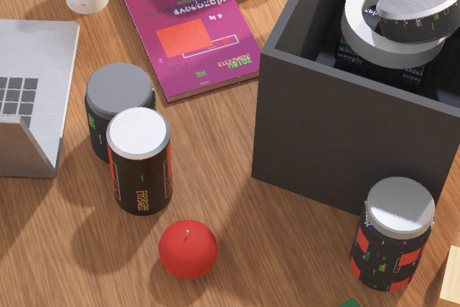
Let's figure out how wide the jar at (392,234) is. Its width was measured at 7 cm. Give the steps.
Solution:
True span ≈ 7.0 cm (as stated)
Answer: 7.0 cm
